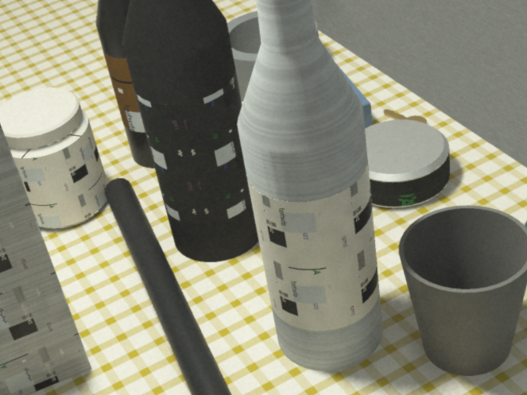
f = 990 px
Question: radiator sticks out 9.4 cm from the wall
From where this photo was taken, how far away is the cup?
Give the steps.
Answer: Physical size ≈ 7.6 cm
Endpoints: (404, 273), (522, 303)
Apparent size = sqrt((522 - 404)^2 + (303 - 273)^2) = 122 px
Distance from the camera = focal length * physical size / apparent size = 990 * 7.6 / 122 = 61.7 cm
